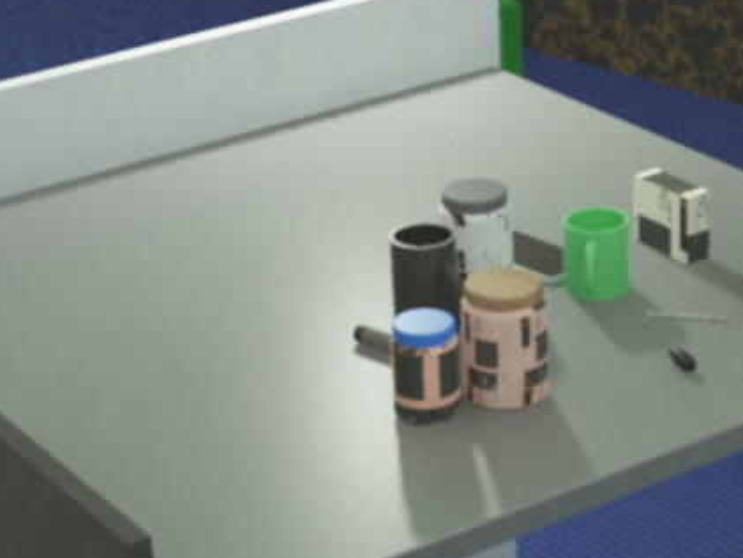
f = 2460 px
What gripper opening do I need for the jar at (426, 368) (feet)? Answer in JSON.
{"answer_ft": 0.2}
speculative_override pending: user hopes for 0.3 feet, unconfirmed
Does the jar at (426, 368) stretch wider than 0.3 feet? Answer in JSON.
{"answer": false}
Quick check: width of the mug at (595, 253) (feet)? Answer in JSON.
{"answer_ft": 0.2}
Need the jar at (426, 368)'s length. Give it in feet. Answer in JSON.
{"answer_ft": 0.3}
